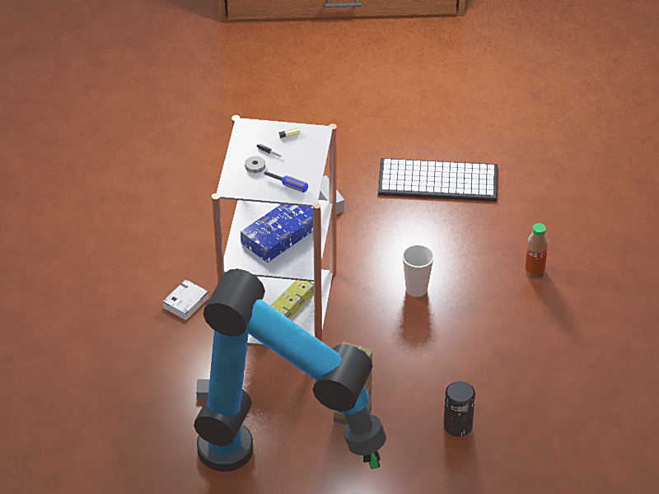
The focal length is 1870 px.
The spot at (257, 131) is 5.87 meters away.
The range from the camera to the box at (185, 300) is 6.22 meters.
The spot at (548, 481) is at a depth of 5.73 meters.
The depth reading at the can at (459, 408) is 5.75 meters.
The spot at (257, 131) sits 5.87 meters from the camera.
